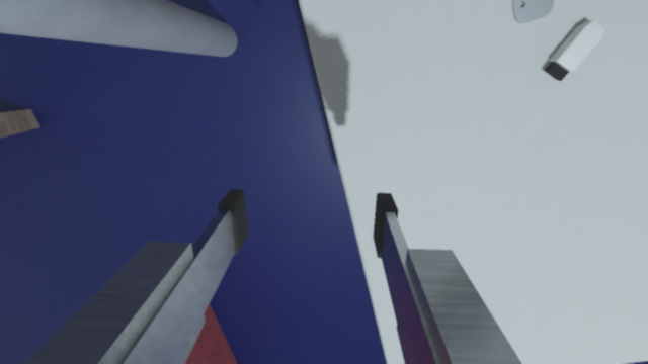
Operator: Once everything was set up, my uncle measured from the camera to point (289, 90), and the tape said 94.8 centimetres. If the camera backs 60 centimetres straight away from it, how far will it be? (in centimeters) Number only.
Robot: 154.8
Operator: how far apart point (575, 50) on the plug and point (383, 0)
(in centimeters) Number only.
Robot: 14.8
